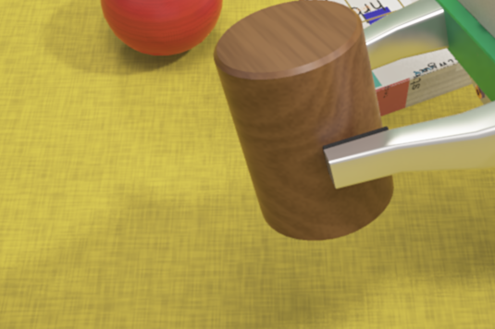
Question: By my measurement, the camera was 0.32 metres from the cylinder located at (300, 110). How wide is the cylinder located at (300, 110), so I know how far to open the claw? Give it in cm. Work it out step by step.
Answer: Depth = 32.0 cm (your figure)
Opposite edges: (238, 134), (378, 106)
Size in the image = √((378 − 238)² + (134 − 106)²) = 143 px
Focal length ≈ 830 px
Actual size = depth × size in the image / focal length = 32.0 × 143 / 830 = 5.5 cm
